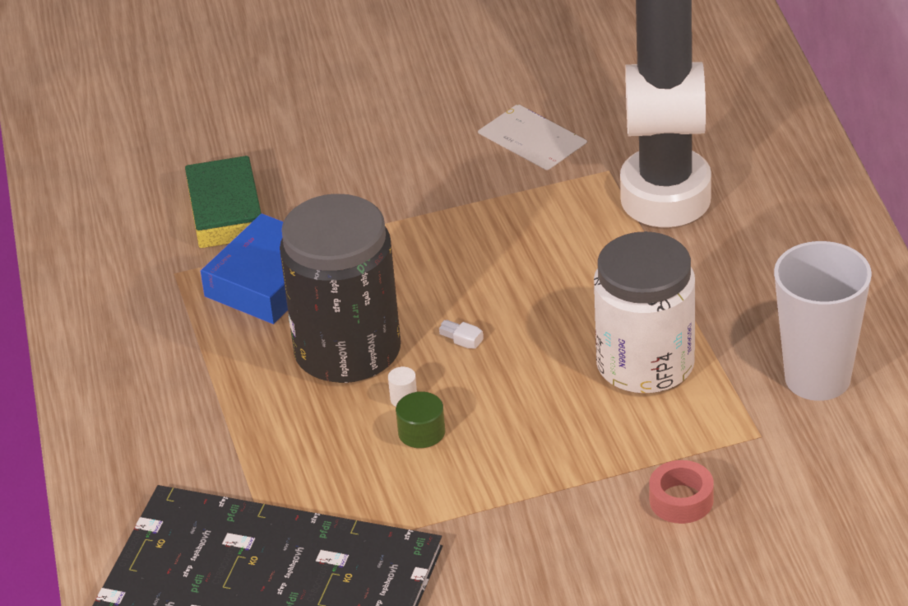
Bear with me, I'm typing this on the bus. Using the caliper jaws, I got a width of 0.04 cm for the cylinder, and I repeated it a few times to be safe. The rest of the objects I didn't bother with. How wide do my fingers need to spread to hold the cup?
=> about 0.06 m
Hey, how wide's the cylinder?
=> That 0.04 cm doesn't fit this picture. I'd estimate 0.04 m.
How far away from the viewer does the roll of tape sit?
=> about 1.97 m
